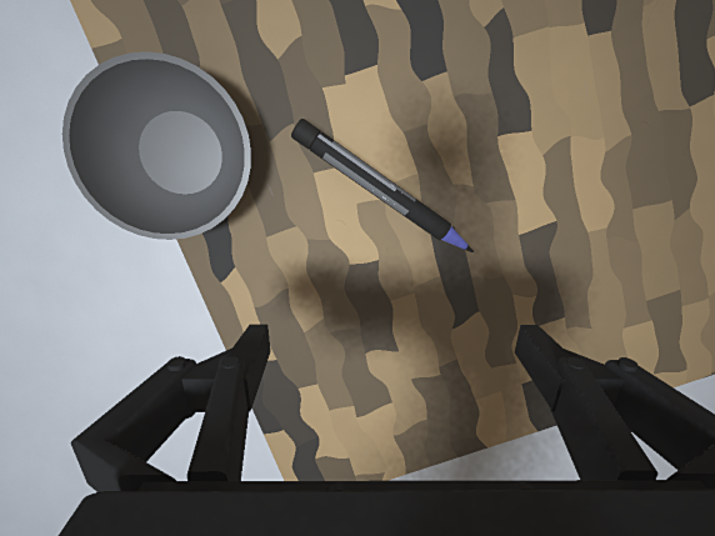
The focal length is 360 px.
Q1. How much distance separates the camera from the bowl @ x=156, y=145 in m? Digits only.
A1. 0.196

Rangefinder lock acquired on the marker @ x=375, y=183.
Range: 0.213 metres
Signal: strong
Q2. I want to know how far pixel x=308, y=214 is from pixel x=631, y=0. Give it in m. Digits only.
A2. 0.23

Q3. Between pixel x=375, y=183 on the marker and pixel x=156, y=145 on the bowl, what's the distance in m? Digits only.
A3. 0.127

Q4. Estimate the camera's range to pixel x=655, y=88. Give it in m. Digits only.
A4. 0.224

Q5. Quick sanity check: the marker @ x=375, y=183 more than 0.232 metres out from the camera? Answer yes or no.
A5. no

